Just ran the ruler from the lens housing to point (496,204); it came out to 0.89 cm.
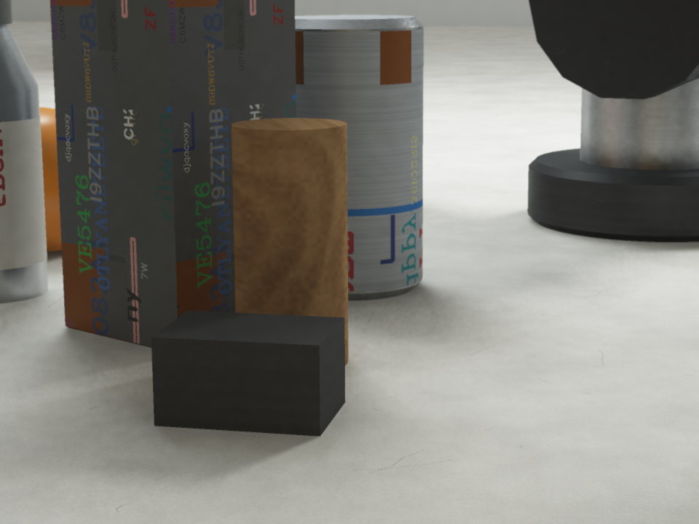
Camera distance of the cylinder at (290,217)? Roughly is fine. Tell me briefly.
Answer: Somewhere near 0.5m.
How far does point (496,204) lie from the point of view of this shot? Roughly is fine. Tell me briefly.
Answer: I think there's been a mix-up: it looks like 0.89m, not 0.89 cm.
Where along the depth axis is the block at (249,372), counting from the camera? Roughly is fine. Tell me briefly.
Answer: Roughly 0.45m.
